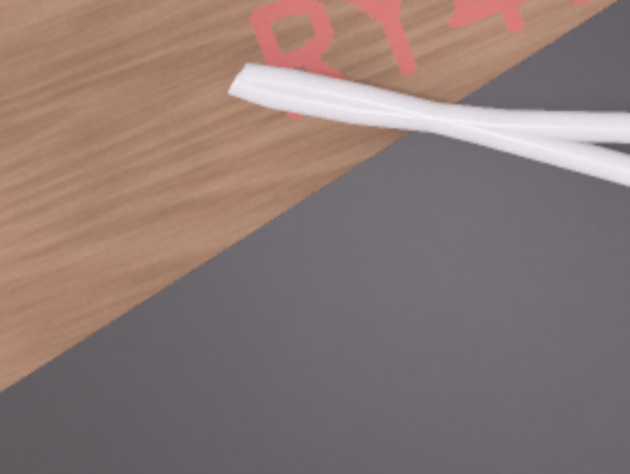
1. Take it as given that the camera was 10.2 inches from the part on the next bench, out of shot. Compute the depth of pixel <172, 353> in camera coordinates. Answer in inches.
about 9.2 inches
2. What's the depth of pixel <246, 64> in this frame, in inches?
about 8.8 inches
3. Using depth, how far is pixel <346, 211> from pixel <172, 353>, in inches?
about 1.5 inches
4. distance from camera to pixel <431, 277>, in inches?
about 9 inches
